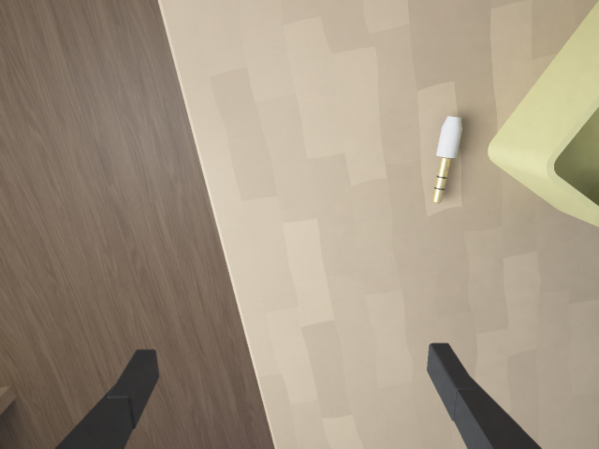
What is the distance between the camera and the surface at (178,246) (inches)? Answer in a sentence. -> Its depth is about 46.3 inches.
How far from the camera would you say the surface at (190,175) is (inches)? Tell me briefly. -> About 44.1 inches from the camera.
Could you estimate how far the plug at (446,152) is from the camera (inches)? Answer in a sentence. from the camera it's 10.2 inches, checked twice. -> It's 10.2 inches, as stated.
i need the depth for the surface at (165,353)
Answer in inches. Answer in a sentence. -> The camera is 50.4 inches from the surface at (165,353).
